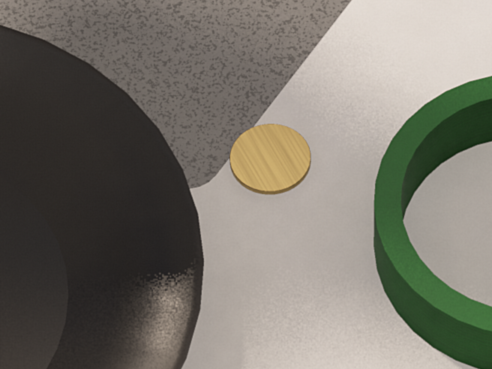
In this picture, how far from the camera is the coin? 35.8 inches
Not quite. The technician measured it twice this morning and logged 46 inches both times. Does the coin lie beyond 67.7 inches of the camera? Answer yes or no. no
